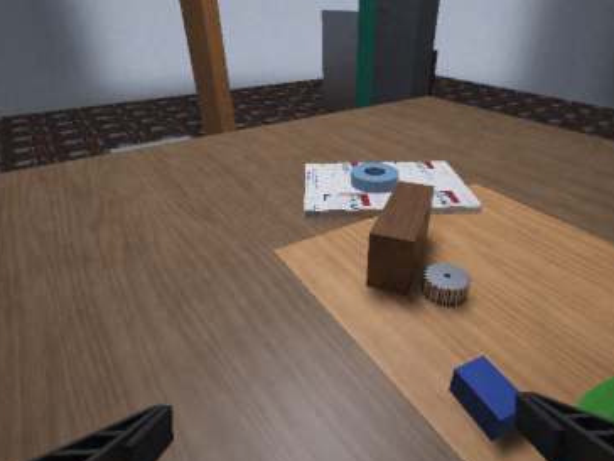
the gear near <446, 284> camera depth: 34.4 cm
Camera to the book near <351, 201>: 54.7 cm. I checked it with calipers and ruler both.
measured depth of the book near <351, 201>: 54.7 cm
